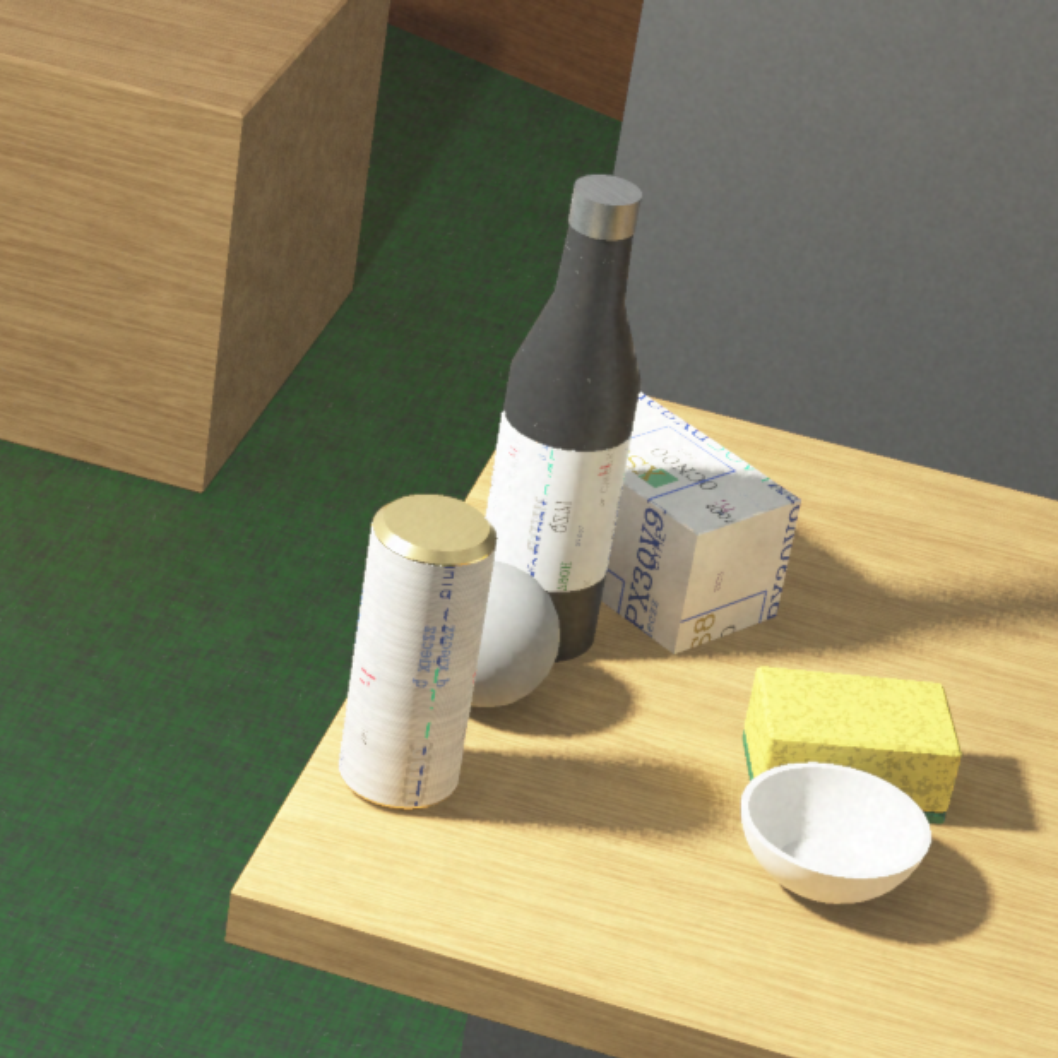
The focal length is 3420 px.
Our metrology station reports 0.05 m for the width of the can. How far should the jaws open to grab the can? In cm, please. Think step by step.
True size ≈ 5.0 cm (given)
No estimate is needed, so the answer is 5.0 cm.
